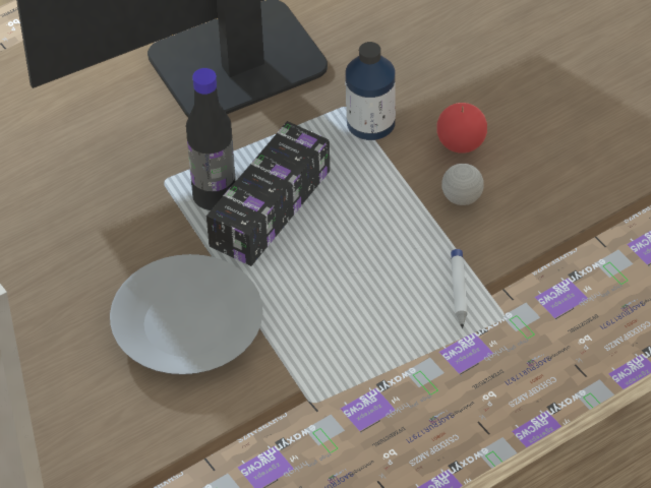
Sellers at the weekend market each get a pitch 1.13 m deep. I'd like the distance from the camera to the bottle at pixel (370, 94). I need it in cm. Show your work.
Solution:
True size ~ 6.6 cm
Opposite edges: (346, 90), (395, 90)
Apparent size = 395 - 346 = 49 px
Focal length ~ 2580 px
Distance = focal length * true size / apparent size = 2580 * 6.6 / 49 = 347.5 cm
